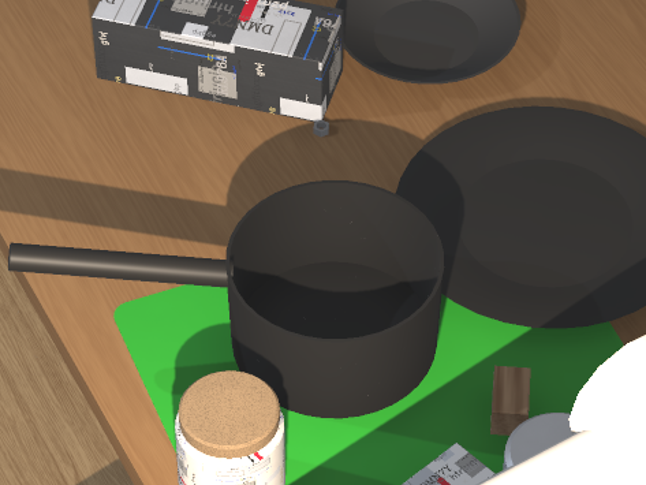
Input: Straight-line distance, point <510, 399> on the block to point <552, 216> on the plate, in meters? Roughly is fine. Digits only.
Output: 0.2
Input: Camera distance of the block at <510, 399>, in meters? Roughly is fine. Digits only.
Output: 2
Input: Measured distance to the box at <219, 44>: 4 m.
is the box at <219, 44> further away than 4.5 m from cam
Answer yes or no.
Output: No.
